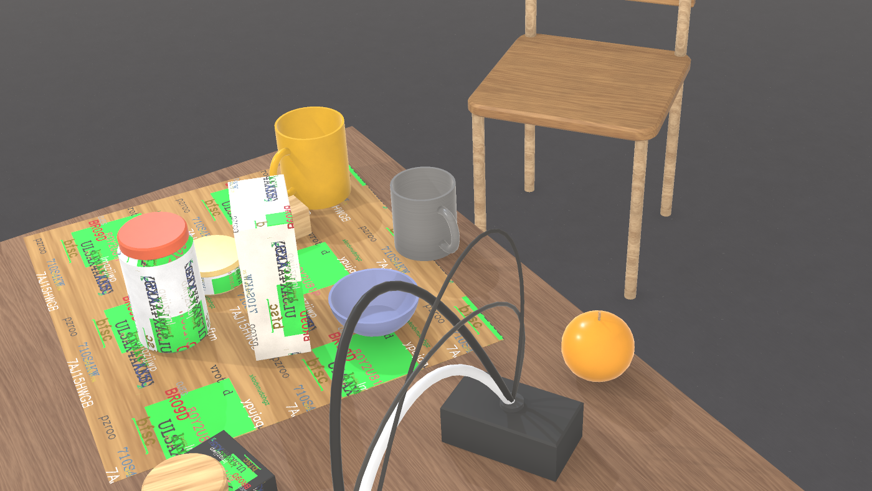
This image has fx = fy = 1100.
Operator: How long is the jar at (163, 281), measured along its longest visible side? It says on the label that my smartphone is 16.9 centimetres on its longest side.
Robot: The true length of the jar at (163, 281), not its pixel size, is 15.6 centimetres.
